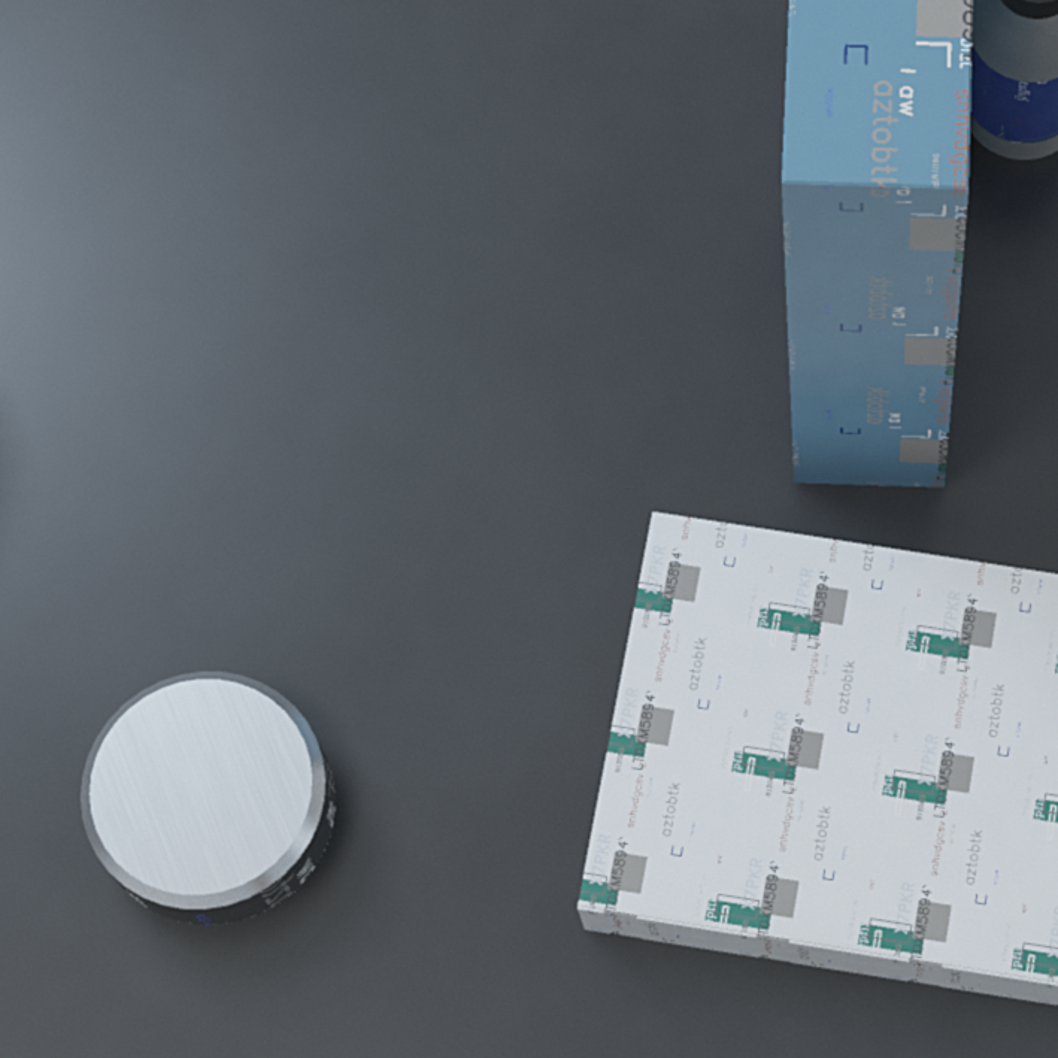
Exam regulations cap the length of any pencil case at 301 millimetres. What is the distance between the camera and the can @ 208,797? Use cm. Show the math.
Real size ≈ 8.4 cm
Endpoints: (111, 874), (306, 722)
Size in pixels = √((306 − 111)² + (874 − 722)²) = 247 px
Focal length ≈ 3530 px
Distance = focal length × real size / size in pixels = 3530 × 8.4 / 247 = 120.0 cm
